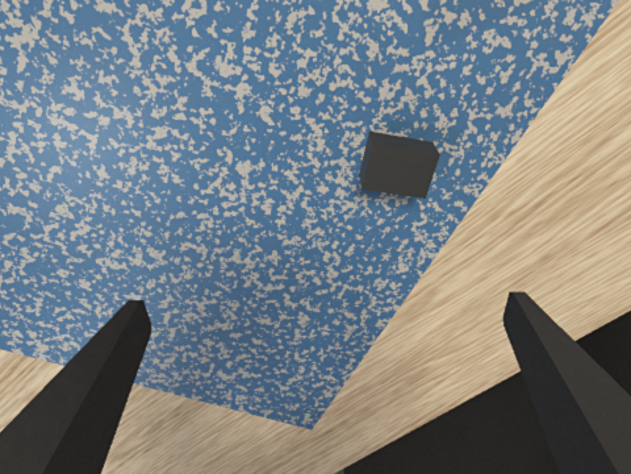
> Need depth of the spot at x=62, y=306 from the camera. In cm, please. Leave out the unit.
29.5
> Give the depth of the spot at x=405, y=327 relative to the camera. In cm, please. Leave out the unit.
30.9
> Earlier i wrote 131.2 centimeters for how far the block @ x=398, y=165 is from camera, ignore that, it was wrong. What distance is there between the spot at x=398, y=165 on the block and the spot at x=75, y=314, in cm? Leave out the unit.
21.9
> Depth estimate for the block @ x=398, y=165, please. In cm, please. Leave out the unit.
22.8
